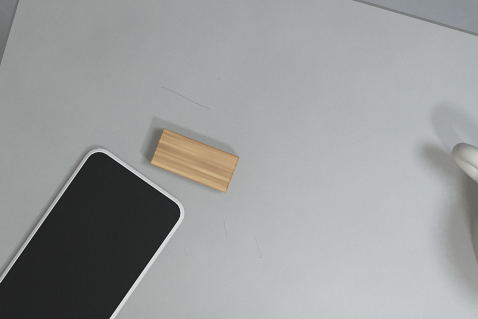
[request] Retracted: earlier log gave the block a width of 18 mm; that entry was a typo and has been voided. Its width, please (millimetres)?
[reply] About 22 millimeters.
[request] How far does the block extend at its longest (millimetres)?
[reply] About 46 millimeters.
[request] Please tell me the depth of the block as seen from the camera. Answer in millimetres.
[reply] About 708 millimeters.
